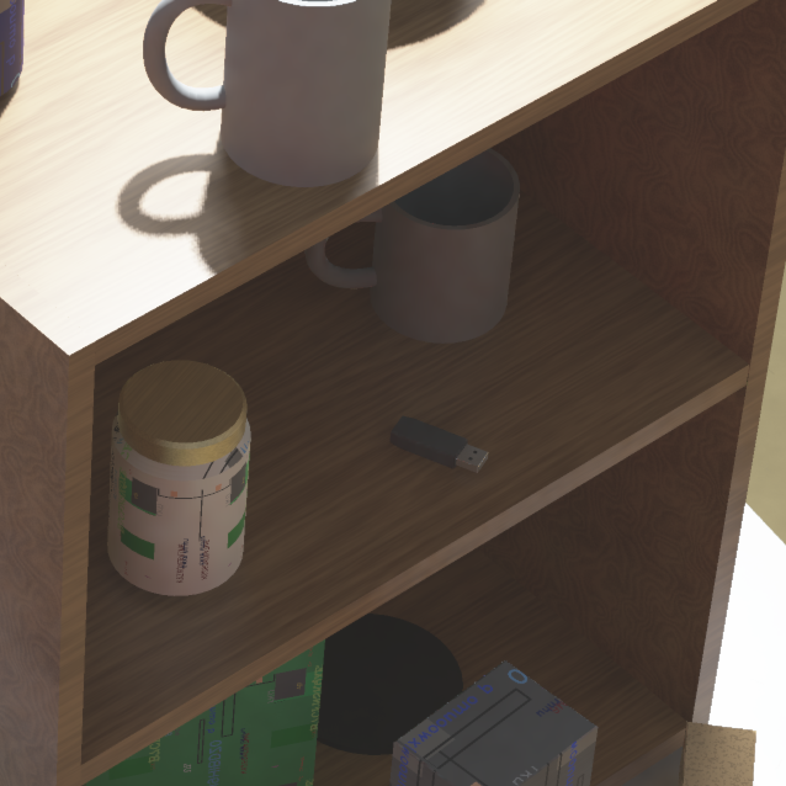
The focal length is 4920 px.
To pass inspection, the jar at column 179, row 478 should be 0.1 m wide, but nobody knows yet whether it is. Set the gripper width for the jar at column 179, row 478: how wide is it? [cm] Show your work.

Distance ≈ 229.6 cm
Edges: (110, 473), (246, 482)
Size in pixels = √((246 - 110)² + (482 - 473)²) = 136 px
Real size = distance × size in pixels / focal length = 229.6 × 136 / 4920 = 6.3 cm
